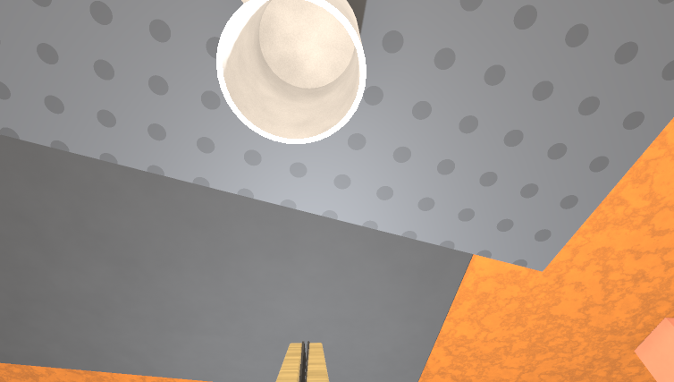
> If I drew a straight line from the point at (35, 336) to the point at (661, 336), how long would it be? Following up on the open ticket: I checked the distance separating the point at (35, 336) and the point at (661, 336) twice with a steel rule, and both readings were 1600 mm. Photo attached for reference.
1600 mm
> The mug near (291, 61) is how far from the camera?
approx. 217 mm
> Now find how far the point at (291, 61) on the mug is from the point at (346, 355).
approx. 295 mm
